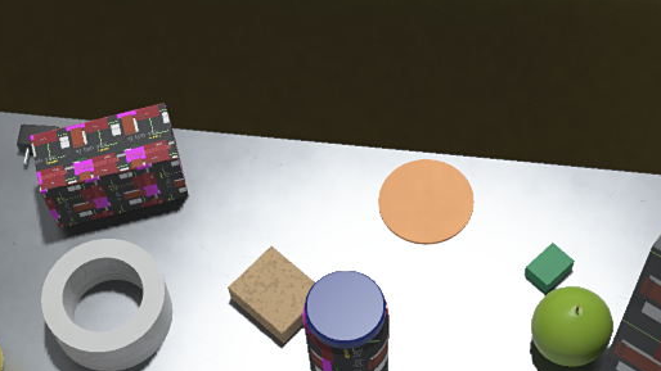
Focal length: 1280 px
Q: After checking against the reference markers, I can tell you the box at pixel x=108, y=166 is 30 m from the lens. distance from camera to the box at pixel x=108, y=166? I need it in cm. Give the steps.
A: 30 m can't be right, so I'll go by the picture.
True size ~ 13.3 cm
Edges: (39, 183), (176, 149)
Apparent size = sqrt((176 - 39)**2 + (183 - 149)**2) = 141 px
Depth = focal length * true size / apparent size = 1280 * 13.3 / 141 = 120.7 cm
